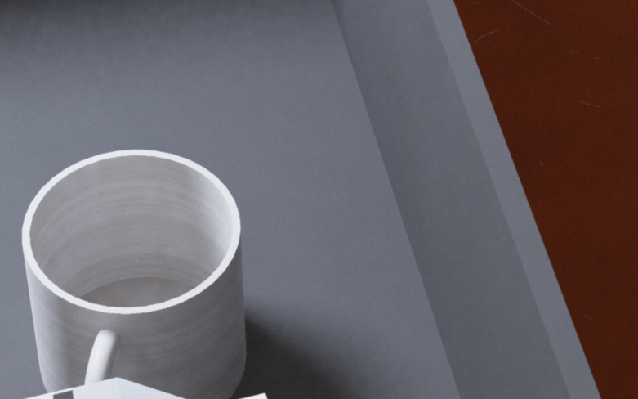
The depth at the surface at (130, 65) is 126.8cm.
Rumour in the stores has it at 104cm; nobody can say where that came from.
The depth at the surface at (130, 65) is 126.8cm.
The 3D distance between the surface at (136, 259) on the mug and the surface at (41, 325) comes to 8.2cm.
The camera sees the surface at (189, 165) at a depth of 110.9cm.
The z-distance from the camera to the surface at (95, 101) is 125.2cm.
